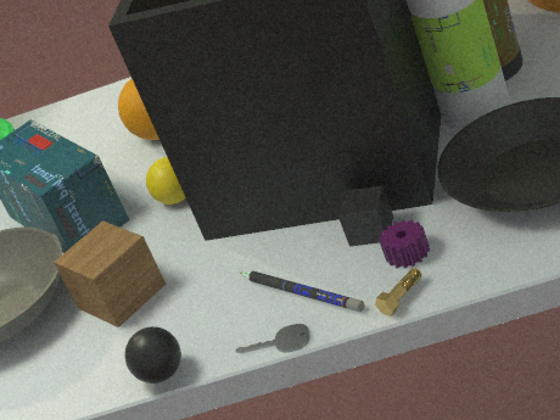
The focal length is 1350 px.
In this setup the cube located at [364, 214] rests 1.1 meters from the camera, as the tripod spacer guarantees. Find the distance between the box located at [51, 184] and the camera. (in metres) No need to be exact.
approximately 1.2 meters
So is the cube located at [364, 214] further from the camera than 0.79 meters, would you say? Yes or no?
yes
